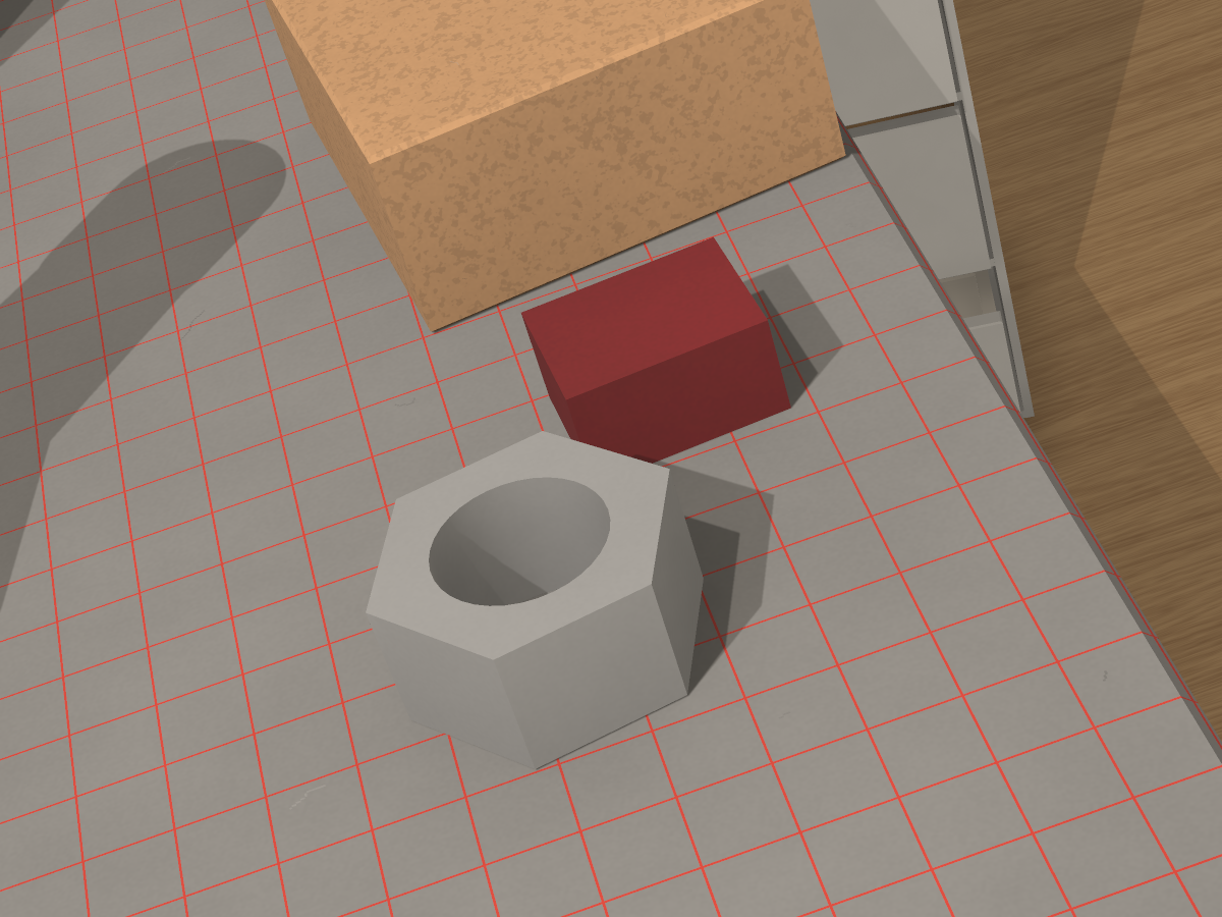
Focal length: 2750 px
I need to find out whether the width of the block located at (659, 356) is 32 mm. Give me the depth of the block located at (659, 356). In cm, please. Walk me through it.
Real size ~ 3.4 cm
Edge pixels: (552, 401), (765, 317)
Apparent size = sqrt((765 - 552)**2 + (401 - 317)**2) = 229 px
Distance from the camera = focal length * real size / apparent size = 2750 * 3.4 / 229 = 40.8 cm
